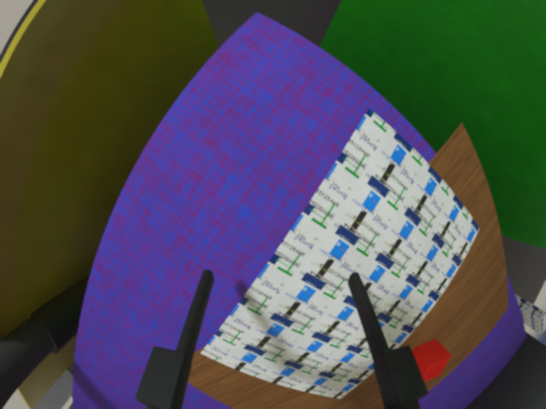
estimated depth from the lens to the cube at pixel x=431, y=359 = 7 in.
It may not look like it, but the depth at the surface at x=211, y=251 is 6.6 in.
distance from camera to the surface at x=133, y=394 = 7.7 in.
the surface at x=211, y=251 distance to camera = 6.6 in.
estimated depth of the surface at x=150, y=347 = 7.1 in.
